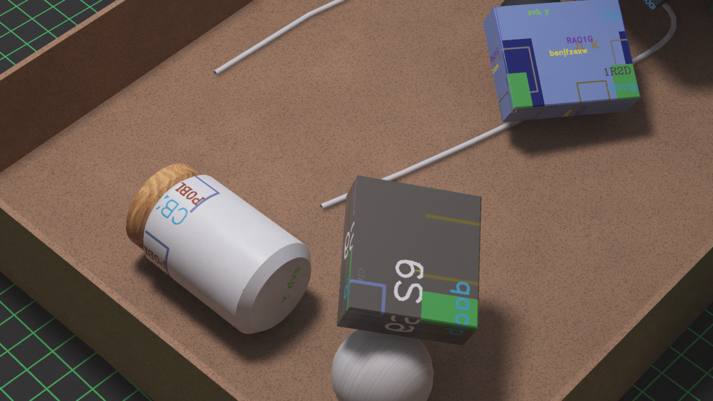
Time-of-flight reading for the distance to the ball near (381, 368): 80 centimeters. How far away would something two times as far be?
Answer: It works out to 160 centimeters.
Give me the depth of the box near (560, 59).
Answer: The range from the camera to the box near (560, 59) is 96.1 centimeters.
